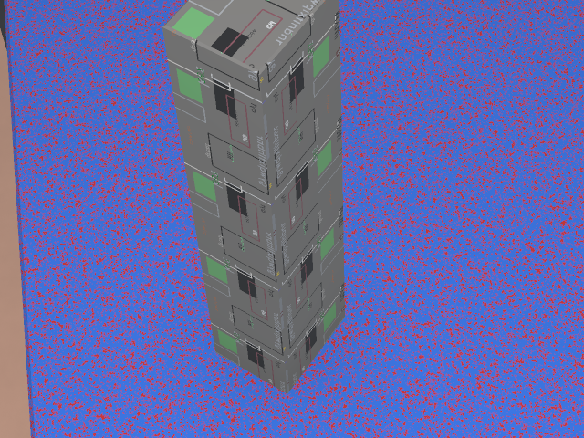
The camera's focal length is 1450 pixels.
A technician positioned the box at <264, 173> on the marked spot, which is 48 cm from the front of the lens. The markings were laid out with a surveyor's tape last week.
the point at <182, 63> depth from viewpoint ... 46 cm
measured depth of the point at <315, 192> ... 52 cm
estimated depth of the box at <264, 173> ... 48 cm
